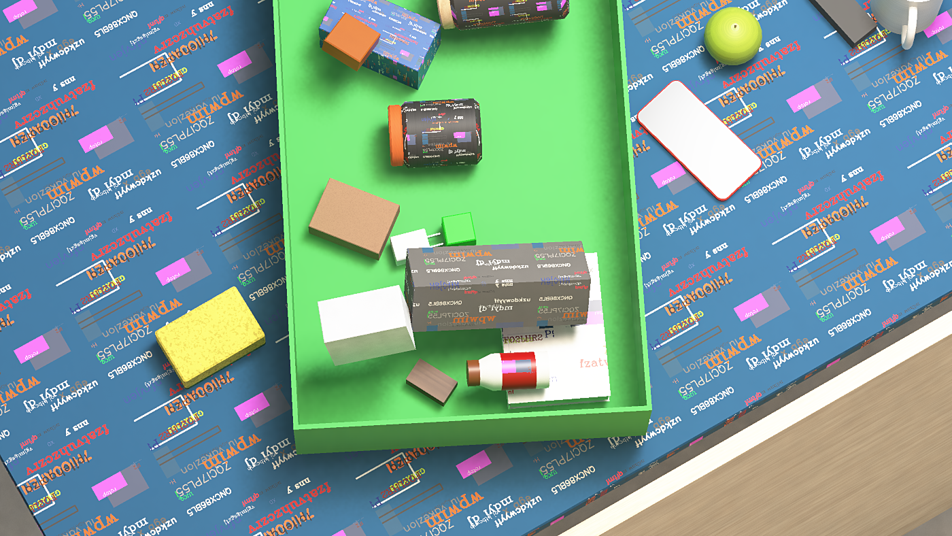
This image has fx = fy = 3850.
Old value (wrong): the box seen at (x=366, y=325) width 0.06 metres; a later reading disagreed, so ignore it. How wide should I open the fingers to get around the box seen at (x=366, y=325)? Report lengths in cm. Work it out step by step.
Distance from the camera: about 427.5 cm
Edge pixels: (323, 334), (409, 316)
Size in pixels = sqrt((409 - 323)^2 + (334 - 316)^2) = 88 px
Actual size = distance from the camera * size in pixels / focal length = 427.5 * 88 / 3850 = 9.8 cm
